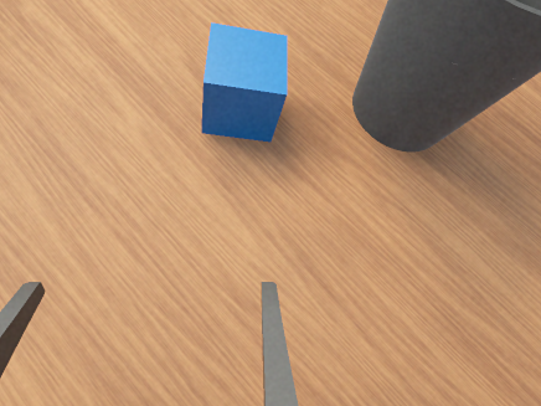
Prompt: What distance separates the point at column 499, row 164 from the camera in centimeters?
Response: ~24.3 cm

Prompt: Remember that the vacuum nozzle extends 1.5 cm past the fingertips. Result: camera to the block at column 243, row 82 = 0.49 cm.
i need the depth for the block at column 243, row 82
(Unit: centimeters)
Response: 0.49 cm can't be right. It looks like about 17.8 cm.

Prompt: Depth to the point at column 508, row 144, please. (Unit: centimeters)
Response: ~25.3 cm

